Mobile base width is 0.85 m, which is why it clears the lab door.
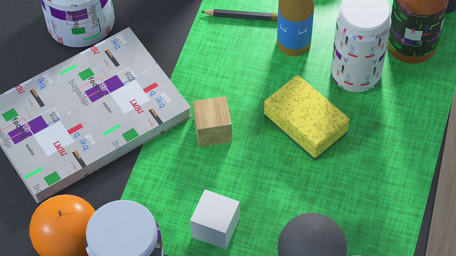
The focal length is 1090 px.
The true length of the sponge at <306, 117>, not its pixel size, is 0.092 m.
